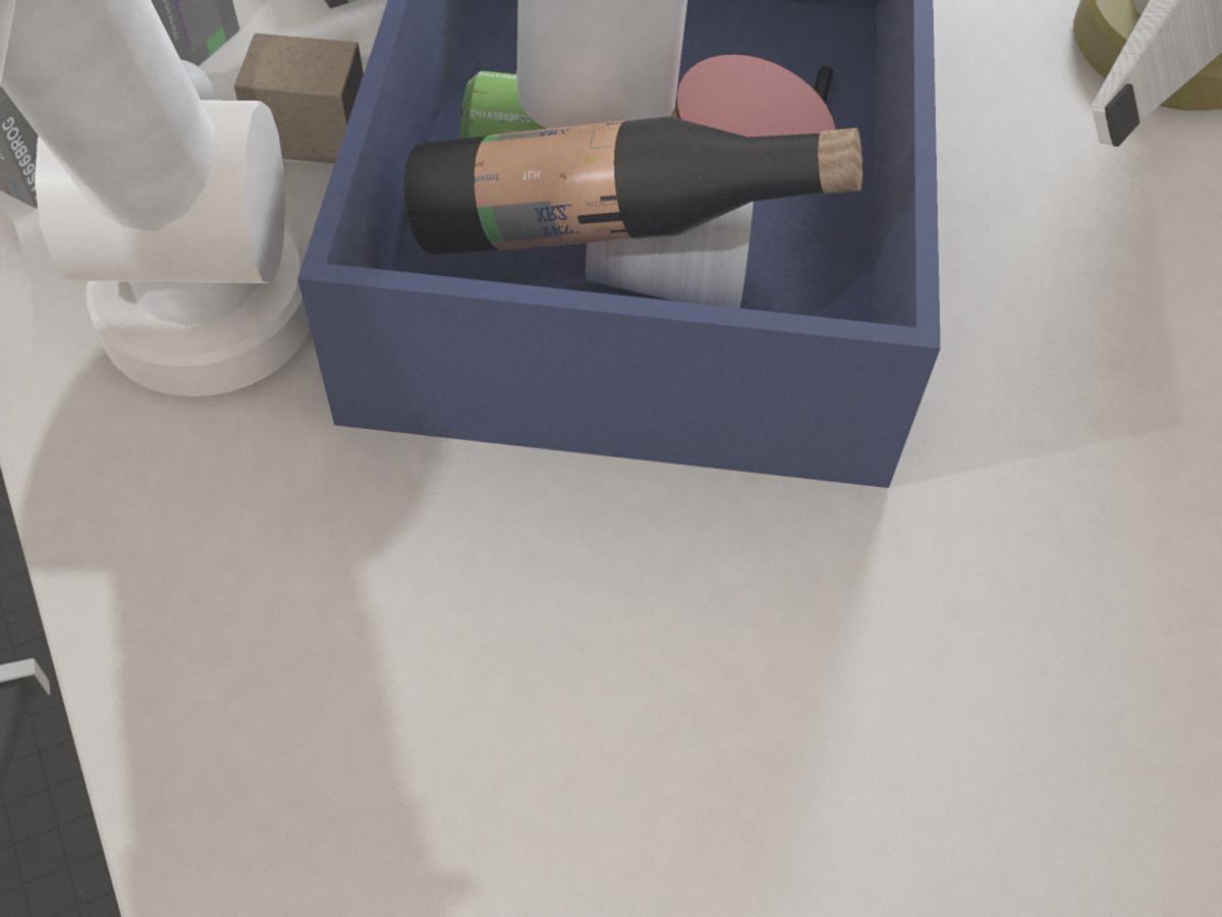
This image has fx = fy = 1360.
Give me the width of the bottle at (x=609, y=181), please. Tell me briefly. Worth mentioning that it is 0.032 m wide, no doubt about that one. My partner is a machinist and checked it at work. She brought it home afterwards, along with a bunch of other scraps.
0.032 m, going by the figure you gave.
